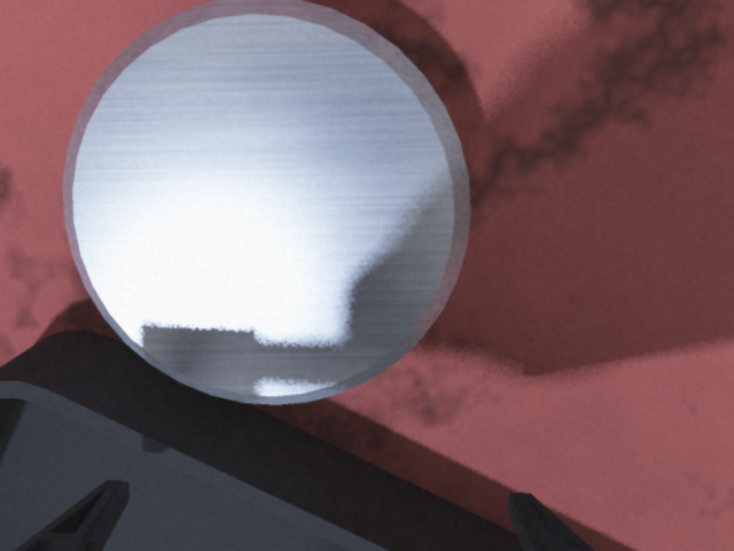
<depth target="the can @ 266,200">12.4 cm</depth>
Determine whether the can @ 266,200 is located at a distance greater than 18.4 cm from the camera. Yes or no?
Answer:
no
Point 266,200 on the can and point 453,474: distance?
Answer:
10.8 cm
